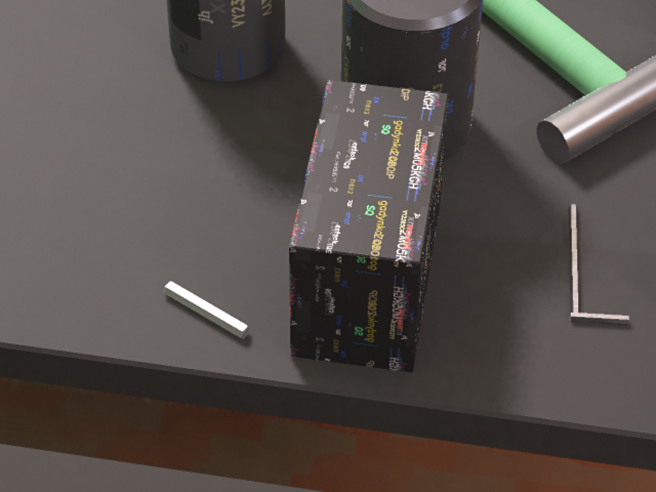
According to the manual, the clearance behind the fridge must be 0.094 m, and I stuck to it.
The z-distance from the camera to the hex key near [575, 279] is 0.966 m.
